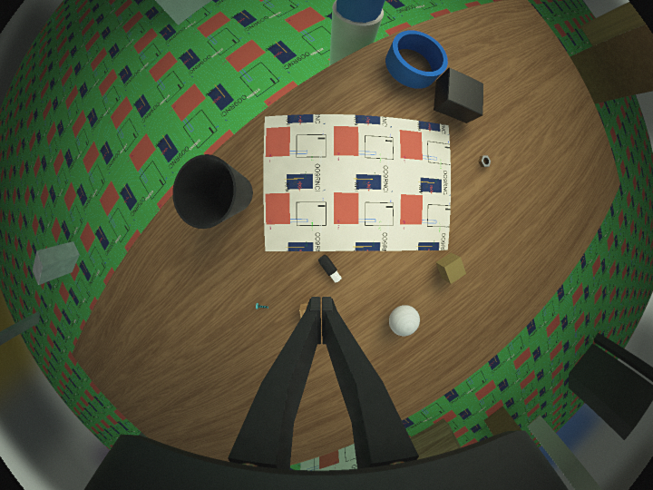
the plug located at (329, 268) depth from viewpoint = 36 centimetres.
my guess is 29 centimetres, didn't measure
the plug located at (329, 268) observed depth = 36 centimetres.
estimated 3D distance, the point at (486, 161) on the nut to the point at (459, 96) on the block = 13 centimetres.
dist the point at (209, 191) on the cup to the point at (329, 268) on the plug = 21 centimetres.
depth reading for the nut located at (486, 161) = 34 centimetres.
